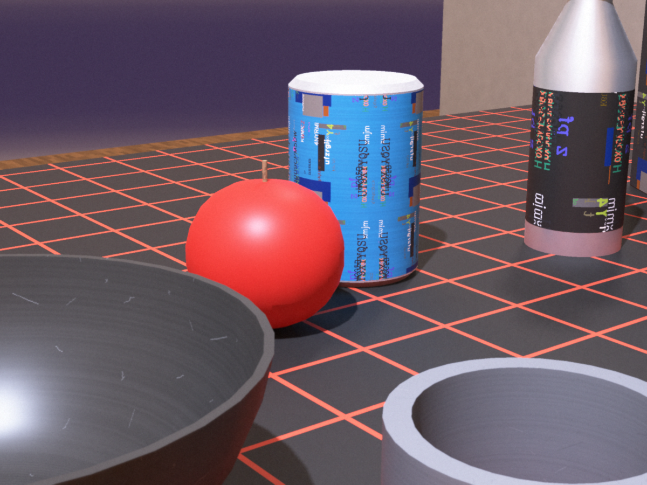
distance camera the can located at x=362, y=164 54.4 centimetres
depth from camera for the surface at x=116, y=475 22.8 centimetres
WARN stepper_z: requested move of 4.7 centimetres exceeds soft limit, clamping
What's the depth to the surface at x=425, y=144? 98 centimetres
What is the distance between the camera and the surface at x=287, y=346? 48.3 centimetres
